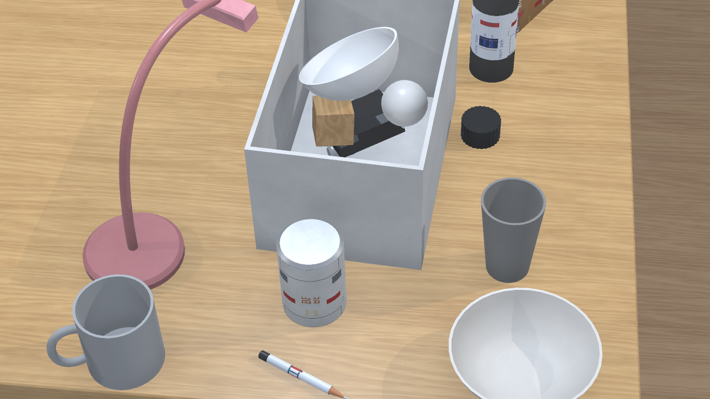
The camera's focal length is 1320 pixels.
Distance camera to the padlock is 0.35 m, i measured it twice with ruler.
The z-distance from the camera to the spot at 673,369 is 2.51 m.
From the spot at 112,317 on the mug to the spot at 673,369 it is 1.36 m.
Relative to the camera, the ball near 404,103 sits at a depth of 1.59 m.
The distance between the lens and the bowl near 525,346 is 1.47 m.
